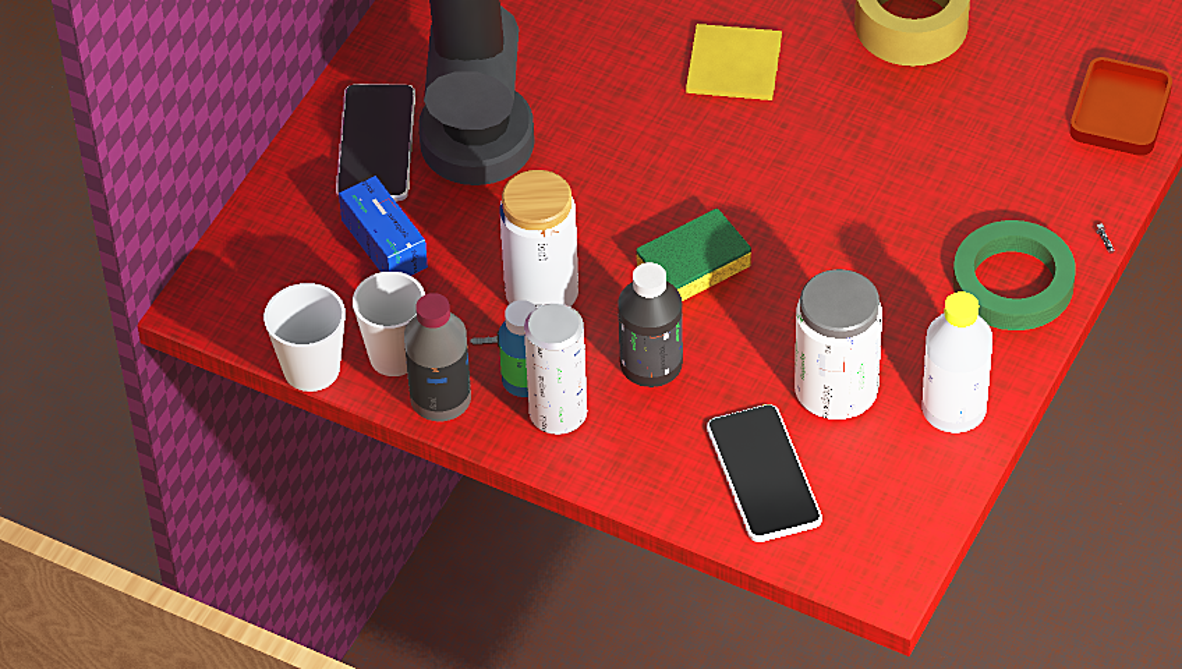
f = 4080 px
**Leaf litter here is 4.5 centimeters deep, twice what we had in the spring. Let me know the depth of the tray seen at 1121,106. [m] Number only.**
3.95

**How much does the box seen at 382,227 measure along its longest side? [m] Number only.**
0.1

